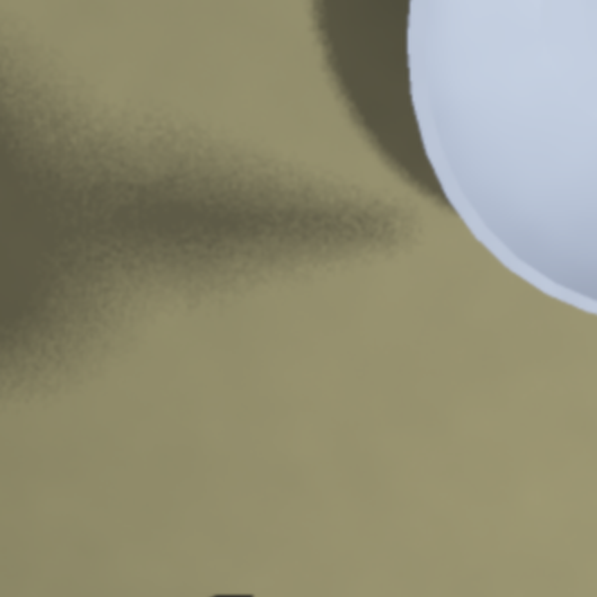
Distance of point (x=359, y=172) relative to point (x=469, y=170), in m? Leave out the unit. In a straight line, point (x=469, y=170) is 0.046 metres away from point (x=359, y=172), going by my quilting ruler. 0.046
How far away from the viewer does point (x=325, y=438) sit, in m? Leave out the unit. 0.268
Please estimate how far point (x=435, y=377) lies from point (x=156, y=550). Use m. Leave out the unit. 0.13
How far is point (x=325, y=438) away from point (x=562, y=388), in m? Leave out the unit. 0.078
